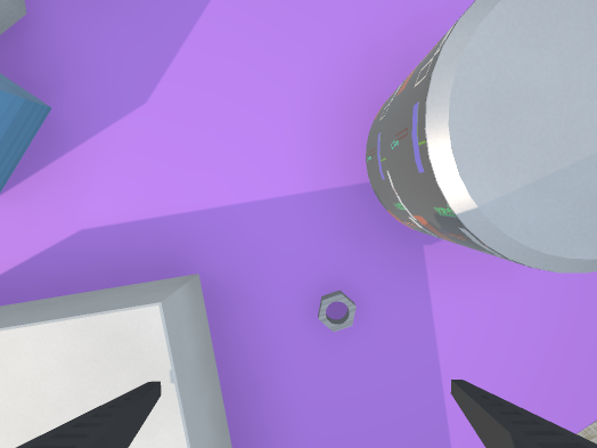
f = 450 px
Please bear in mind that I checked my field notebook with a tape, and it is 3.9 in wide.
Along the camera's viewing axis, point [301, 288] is 8.5 in out.
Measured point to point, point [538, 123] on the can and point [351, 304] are 4.9 in apart.
